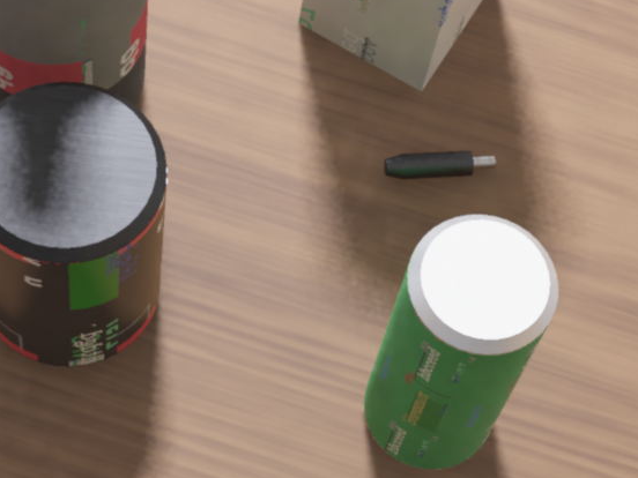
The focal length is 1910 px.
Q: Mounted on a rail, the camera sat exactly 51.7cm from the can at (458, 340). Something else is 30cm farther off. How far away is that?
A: 81.7cm
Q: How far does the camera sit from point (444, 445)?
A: 58.6cm
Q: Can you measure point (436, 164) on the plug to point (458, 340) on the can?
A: 14.1cm
